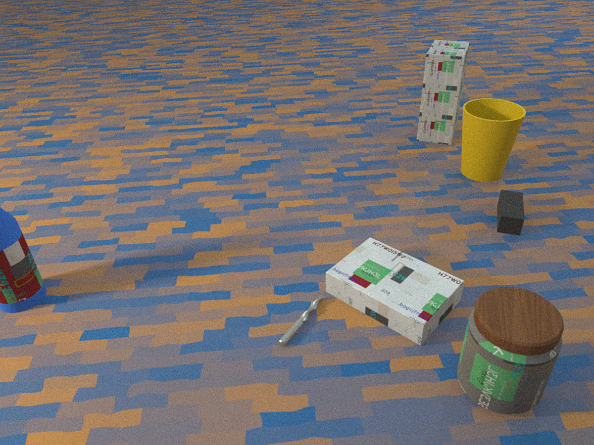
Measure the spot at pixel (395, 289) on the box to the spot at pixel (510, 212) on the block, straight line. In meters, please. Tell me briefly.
My estimate is 0.237 meters.

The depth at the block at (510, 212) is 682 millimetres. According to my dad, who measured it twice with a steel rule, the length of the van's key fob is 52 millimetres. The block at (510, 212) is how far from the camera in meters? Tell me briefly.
I'll go with the given 0.682 meters.

